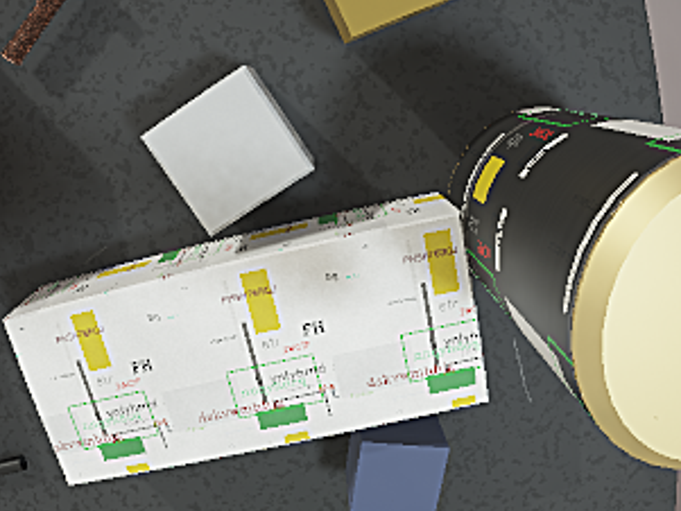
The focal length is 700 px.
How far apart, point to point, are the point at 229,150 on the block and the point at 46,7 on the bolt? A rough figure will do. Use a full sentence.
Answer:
The distance from the point at 229,150 on the block to the point at 46,7 on the bolt is 8 centimetres.
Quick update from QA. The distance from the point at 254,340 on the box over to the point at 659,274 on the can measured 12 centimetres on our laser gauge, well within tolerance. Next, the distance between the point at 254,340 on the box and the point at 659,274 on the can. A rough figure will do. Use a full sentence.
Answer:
A string stretched from the point at 254,340 on the box to the point at 659,274 on the can would measure 12 centimetres.
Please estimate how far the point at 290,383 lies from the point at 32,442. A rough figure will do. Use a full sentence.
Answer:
Measured in 3D, the distance from the point at 290,383 to the point at 32,442 is 11 centimetres.
